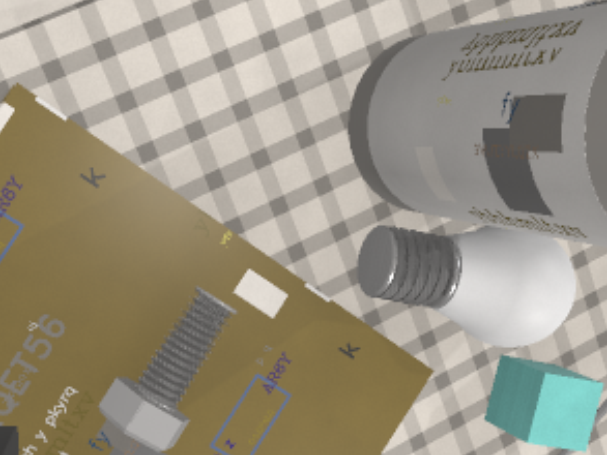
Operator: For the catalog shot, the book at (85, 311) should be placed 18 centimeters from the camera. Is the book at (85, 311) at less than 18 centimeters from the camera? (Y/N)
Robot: N.
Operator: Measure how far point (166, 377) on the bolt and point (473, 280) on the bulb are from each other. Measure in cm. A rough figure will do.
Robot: About 11 centimeters.
